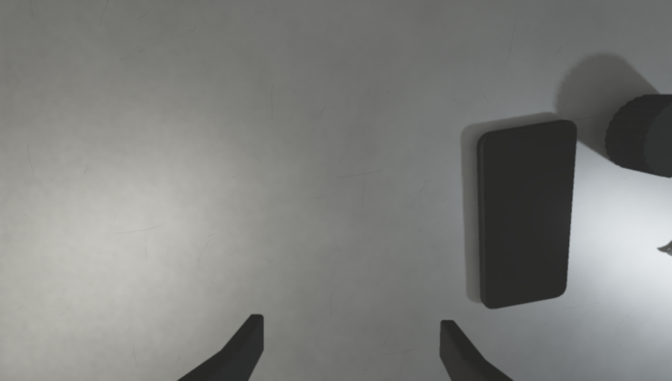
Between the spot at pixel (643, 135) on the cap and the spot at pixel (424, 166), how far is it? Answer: approximately 14.3 cm
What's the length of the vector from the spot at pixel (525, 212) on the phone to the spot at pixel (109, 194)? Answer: approximately 30.7 cm
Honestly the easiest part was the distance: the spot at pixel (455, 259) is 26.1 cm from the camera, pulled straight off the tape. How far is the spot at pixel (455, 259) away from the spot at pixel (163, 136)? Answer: approximately 23.9 cm
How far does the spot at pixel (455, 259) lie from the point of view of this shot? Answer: 26.1 cm
